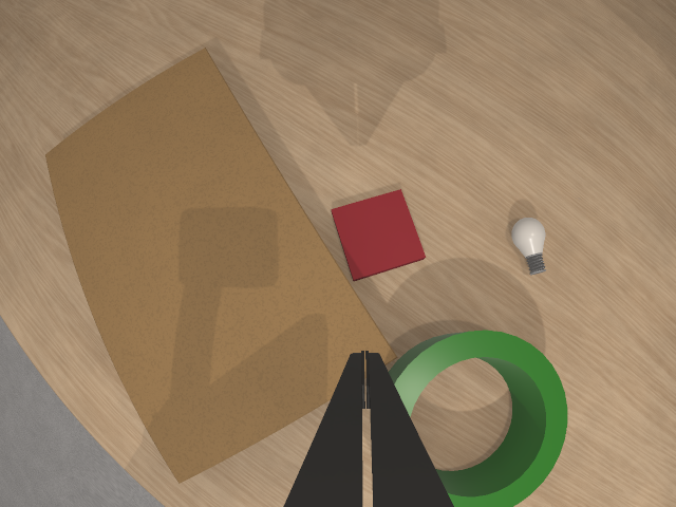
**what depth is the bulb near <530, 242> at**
23.1 centimetres

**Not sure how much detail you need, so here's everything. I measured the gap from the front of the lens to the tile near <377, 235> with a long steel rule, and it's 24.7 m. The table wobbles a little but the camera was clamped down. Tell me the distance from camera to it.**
That 24.7 m doesn't fit this picture. I'd estimate 24.7 centimetres.

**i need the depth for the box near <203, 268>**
22.4 centimetres

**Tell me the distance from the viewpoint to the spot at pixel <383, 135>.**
27.1 centimetres

